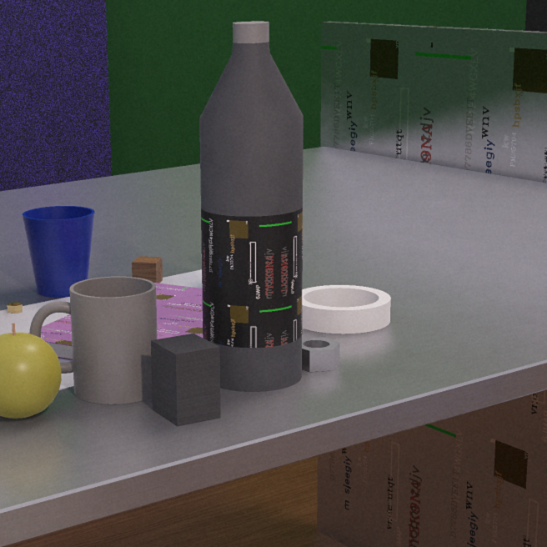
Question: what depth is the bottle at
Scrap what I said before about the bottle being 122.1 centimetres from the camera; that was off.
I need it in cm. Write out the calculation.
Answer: True size ≈ 8.6 cm
Opposite edges: (201, 206), (302, 206)
Size in pixels = 302 − 201 = 101 px
Focal length ≈ 1330 px
Depth = focal length × true size / size in pixels = 1330 × 8.6 / 101 = 113.2 cm
